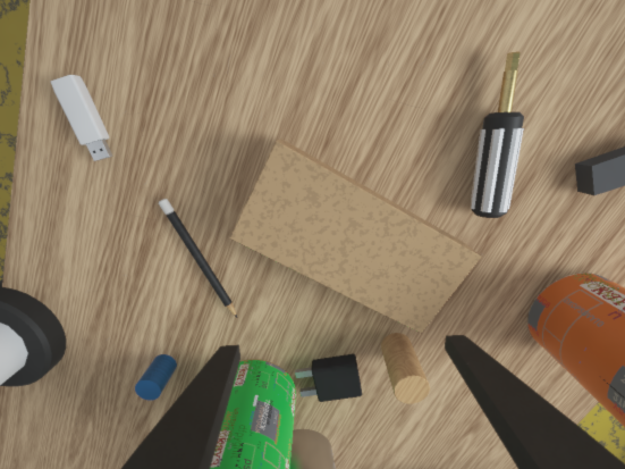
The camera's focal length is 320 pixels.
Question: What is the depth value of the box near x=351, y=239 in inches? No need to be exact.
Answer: Approx. 8 inches.

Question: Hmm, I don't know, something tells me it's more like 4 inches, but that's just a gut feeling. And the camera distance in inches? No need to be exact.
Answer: Approx. 8 inches.

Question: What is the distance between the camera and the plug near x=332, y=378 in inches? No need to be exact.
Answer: Approx. 11 inches.

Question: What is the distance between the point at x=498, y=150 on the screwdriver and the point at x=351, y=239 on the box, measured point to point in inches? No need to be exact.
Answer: Approx. 4 inches.

